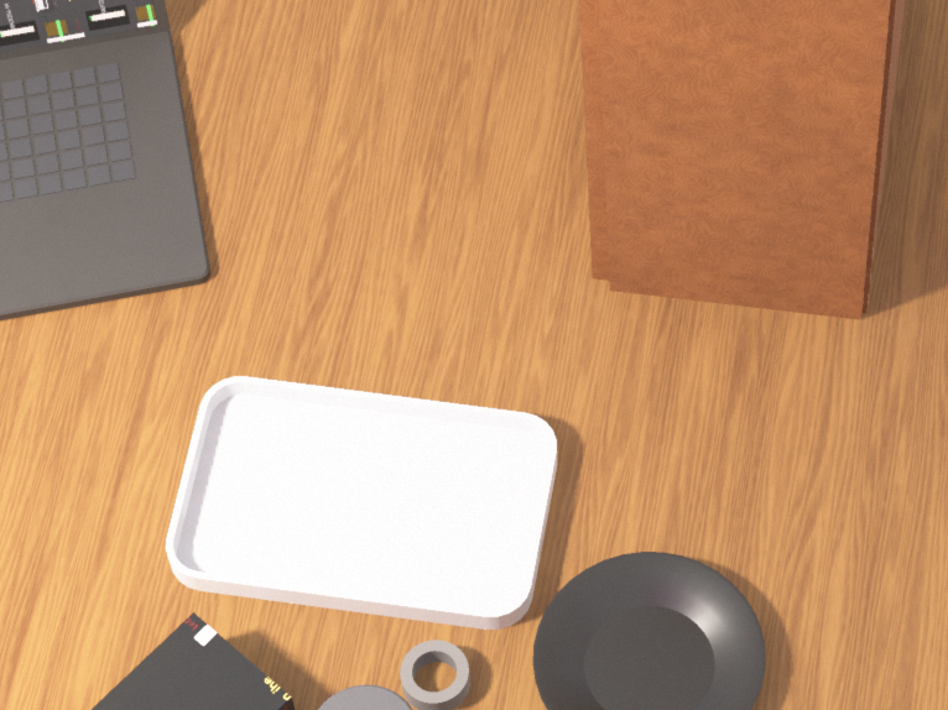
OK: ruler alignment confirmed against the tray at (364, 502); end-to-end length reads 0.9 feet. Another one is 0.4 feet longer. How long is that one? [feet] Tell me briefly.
It works out to 1.3 feet.
